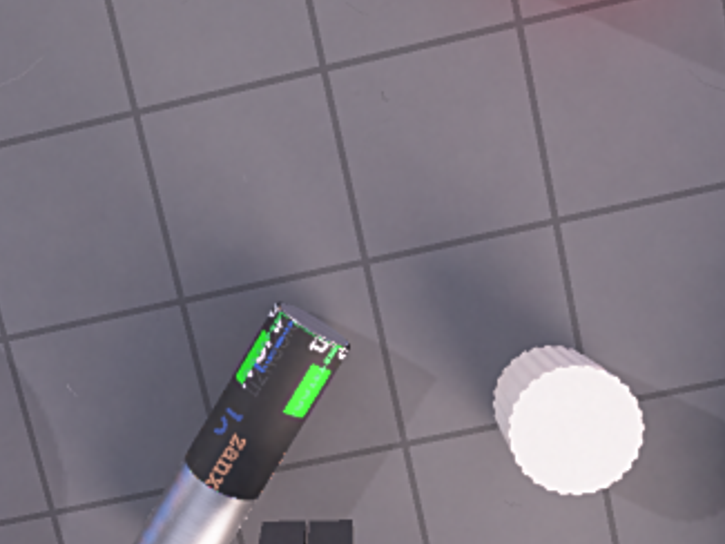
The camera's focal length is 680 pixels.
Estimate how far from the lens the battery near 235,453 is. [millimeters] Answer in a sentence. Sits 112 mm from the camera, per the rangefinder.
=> Relative to the camera, the battery near 235,453 sits at a depth of 112 mm.
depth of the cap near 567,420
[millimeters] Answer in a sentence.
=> The range from the camera to the cap near 567,420 is 105 mm.
